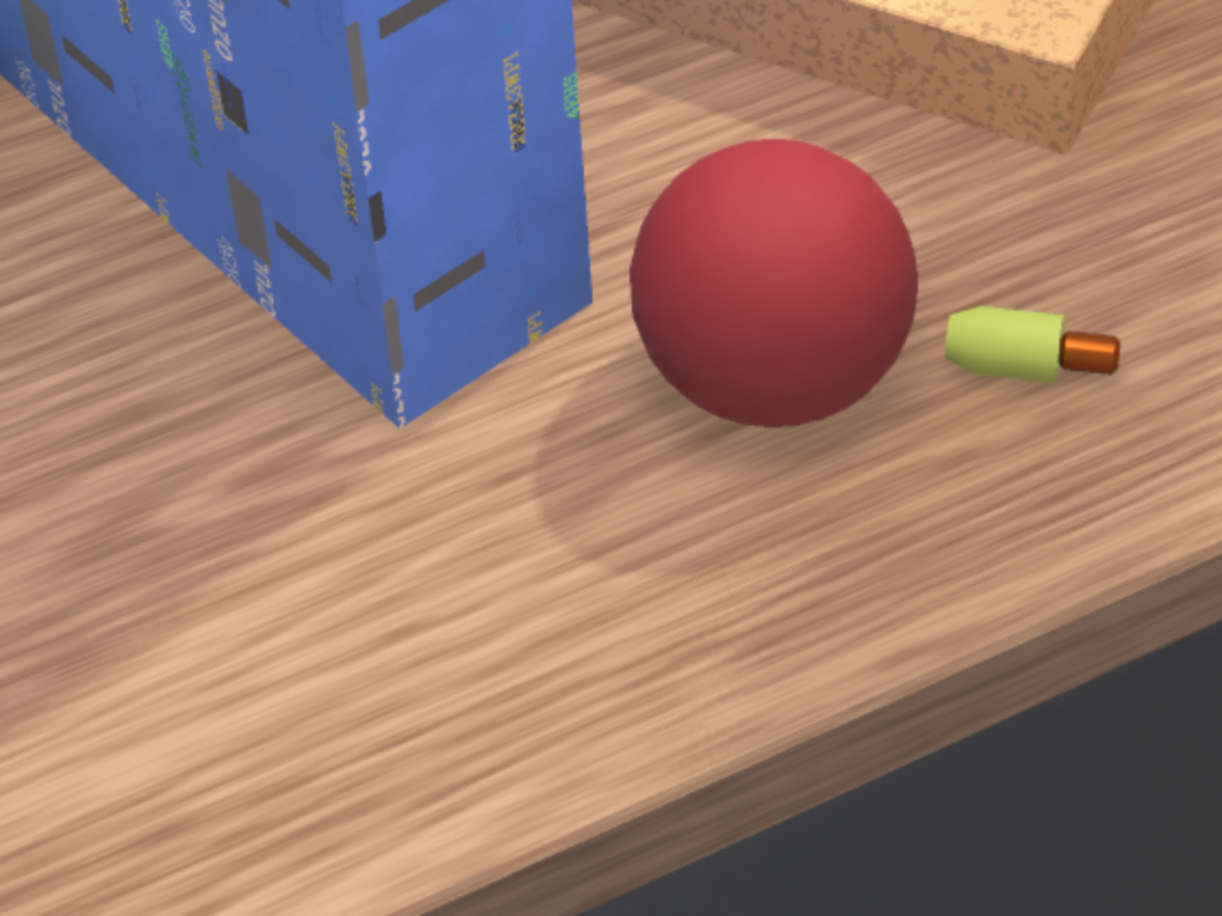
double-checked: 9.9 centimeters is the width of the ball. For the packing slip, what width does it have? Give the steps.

Real size = 9.9 cm (your figure)
So the width is 9.9 cm.
